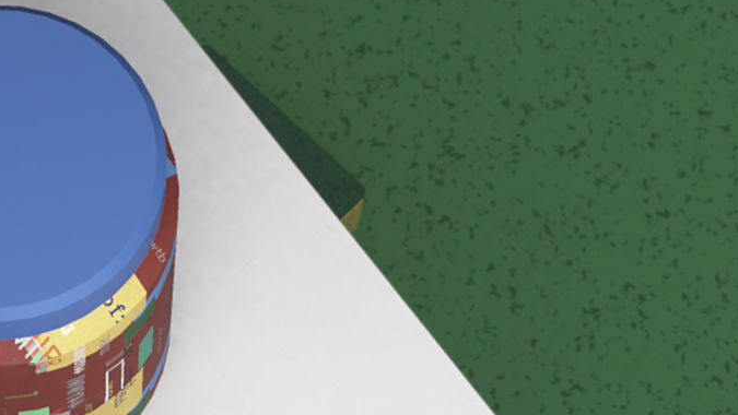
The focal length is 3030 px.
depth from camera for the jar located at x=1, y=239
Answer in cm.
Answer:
Around 57.5 centimetres.
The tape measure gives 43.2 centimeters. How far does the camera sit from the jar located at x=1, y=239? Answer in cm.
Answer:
43.2 centimetres.
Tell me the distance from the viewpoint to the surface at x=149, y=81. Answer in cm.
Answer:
Around 53 centimetres.
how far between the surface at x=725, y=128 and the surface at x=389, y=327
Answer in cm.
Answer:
Around 39.6 centimetres.
